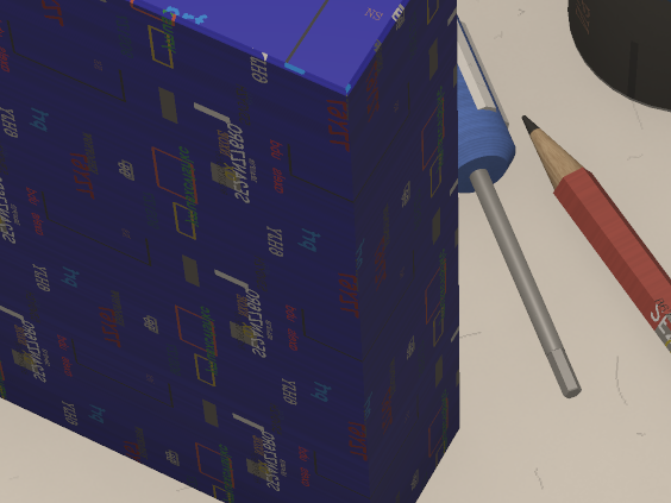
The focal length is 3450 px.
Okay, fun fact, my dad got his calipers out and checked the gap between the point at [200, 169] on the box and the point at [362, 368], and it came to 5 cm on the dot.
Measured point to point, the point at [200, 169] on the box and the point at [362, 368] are 5 cm apart.
